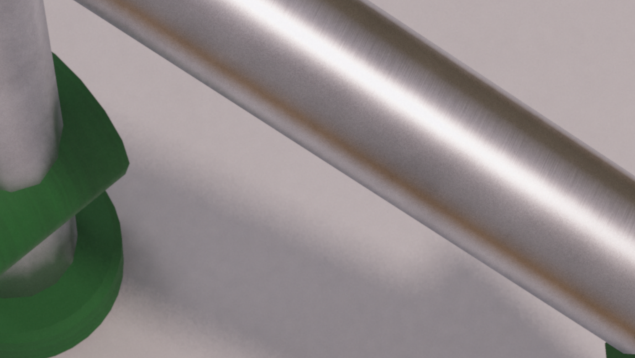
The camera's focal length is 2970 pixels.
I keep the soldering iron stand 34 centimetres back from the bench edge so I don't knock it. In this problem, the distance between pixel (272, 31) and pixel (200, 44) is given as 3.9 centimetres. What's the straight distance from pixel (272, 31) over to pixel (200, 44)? 3.9 centimetres
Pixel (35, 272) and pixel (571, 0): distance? 46.5 centimetres
